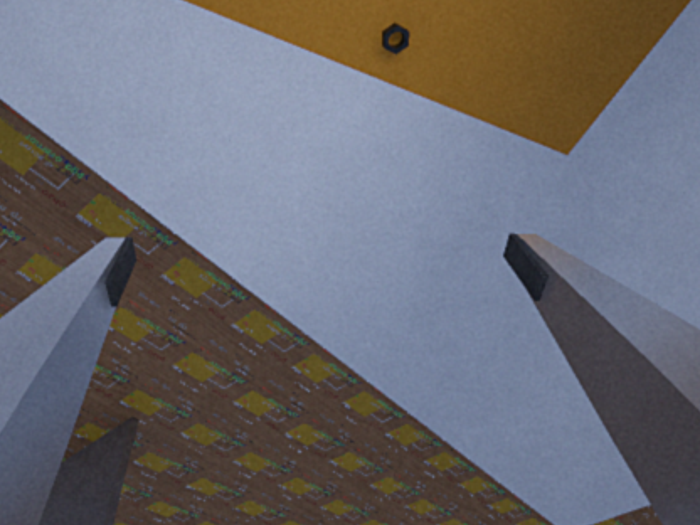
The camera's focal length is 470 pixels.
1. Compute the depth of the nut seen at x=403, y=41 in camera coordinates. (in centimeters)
36.5 cm.
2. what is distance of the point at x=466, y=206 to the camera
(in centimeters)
48.7 cm.
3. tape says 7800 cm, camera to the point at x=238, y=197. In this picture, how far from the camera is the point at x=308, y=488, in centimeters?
262.3 cm.
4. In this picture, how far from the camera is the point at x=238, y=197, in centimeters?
I think there's been a mix-up: it looks like 44.2 cm, not 7800 cm.
